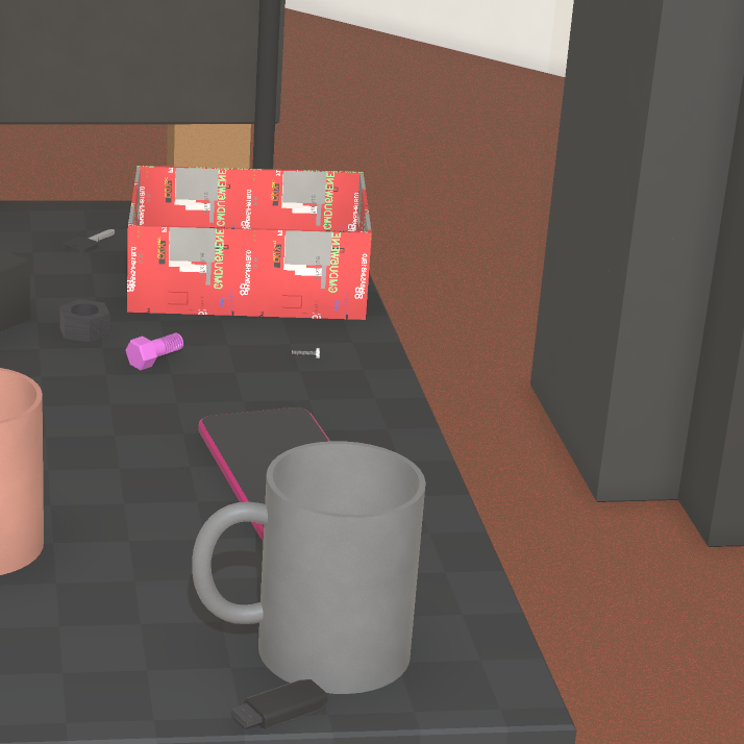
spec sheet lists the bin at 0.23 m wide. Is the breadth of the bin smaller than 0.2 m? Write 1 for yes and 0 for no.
0
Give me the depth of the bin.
That's 1.91 m.
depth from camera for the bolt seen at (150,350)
Depth: 1.82 m.
